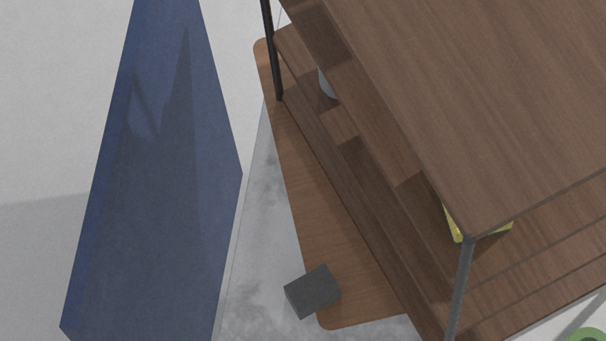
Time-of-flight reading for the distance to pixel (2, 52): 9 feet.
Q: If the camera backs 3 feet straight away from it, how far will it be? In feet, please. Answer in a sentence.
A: It works out to 12 feet.
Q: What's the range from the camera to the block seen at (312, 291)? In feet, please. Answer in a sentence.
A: The block seen at (312, 291) sits 5 feet from the camera.
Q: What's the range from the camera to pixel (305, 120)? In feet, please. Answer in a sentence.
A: Along the camera's viewing axis, pixel (305, 120) is 6 feet out.
